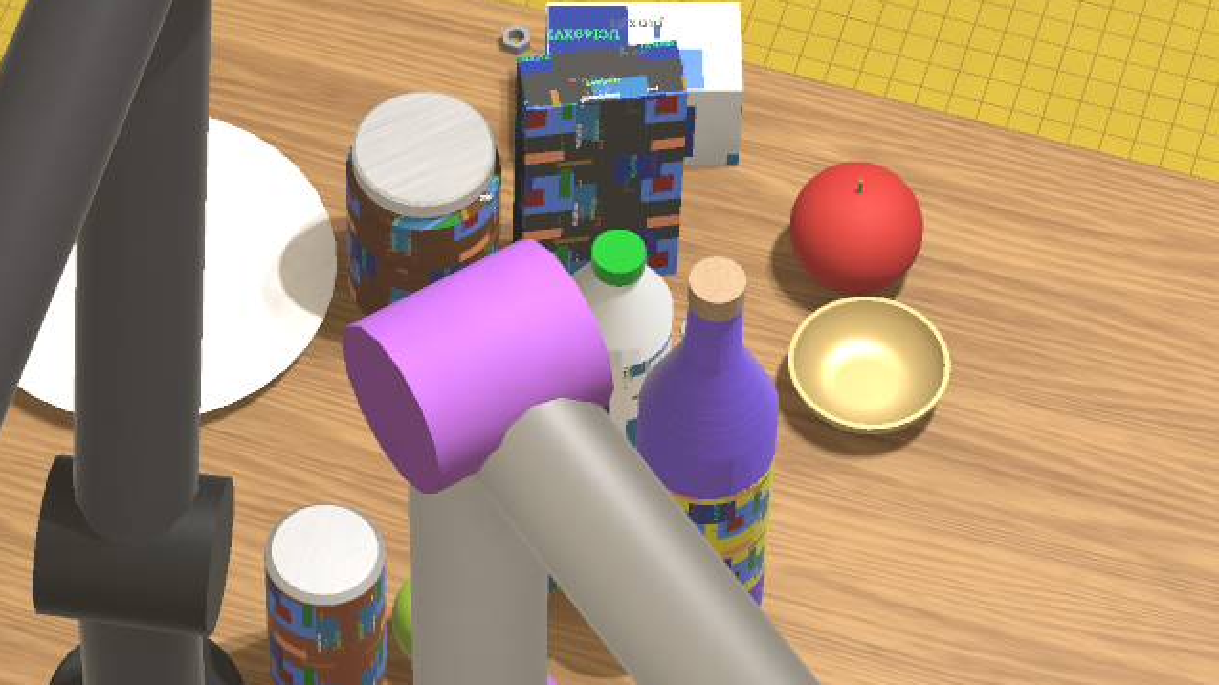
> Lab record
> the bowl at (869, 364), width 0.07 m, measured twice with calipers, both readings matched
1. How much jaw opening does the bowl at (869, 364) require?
0.07 m
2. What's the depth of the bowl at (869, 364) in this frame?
Around 2.52 m
